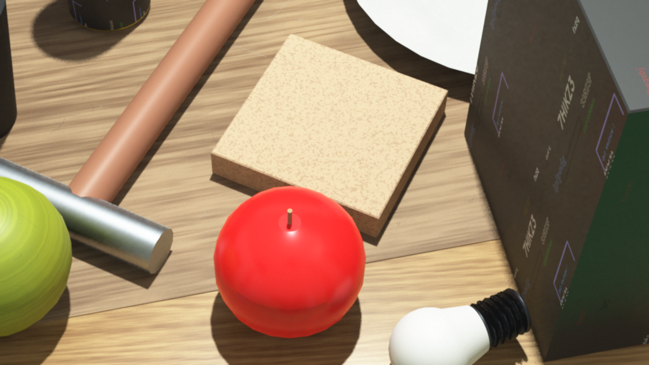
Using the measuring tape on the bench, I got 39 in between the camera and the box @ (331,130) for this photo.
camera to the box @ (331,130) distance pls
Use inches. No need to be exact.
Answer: 39 in.
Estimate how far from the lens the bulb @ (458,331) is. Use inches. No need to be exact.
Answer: 34 in.
